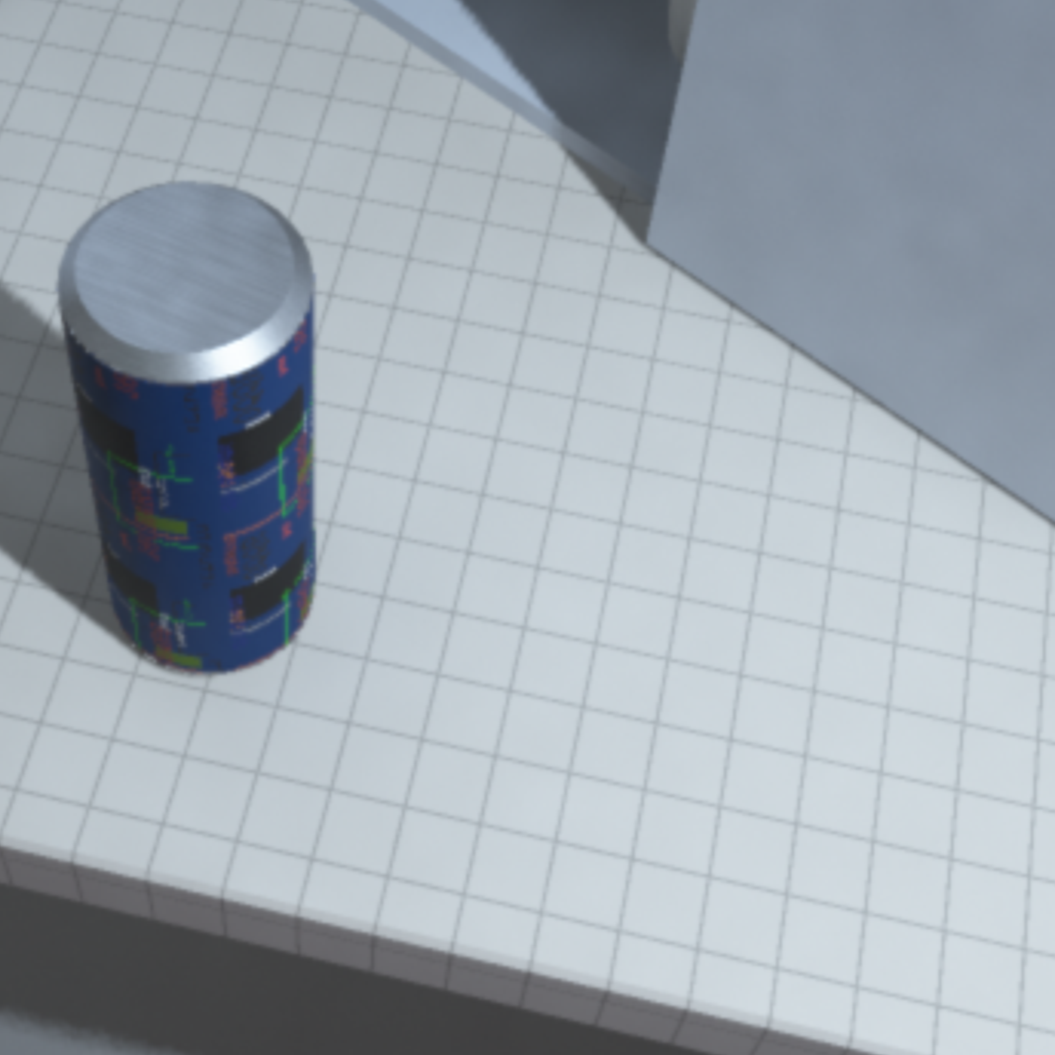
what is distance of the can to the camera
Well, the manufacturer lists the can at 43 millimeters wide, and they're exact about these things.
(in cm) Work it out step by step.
True size ~ 4.3 cm (from the question)
Endpoints: (82, 431), (315, 424)
Apparent size = sqrt((315 - 82)**2 + (431 - 424)**2) = 233 px
Focal length ~ 2010 px
Distance from the camera = focal length * true size / apparent size = 2010 * 4.3 / 233 = 37.1 cm
